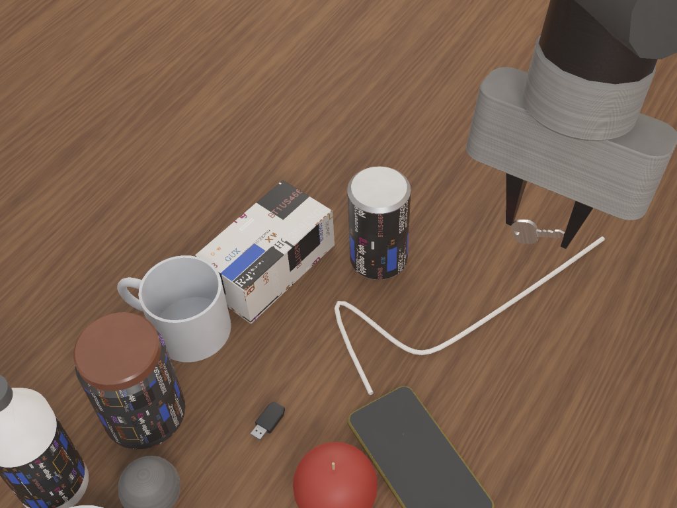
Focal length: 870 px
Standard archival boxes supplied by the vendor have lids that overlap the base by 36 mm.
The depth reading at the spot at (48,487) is 782 mm.
